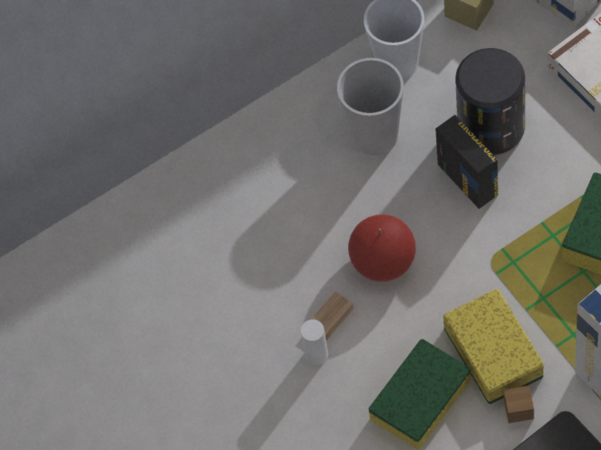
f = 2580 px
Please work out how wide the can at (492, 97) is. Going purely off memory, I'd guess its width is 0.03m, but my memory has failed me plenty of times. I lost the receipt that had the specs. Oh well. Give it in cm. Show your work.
Depth ≈ 273.6 cm
Edges: (456, 101), (525, 101)
Size in the image = 525 − 456 = 69 px
True size = depth × size in the image ÷ focal length = 273.6 × 69 ÷ 2580 = 7.3 cm
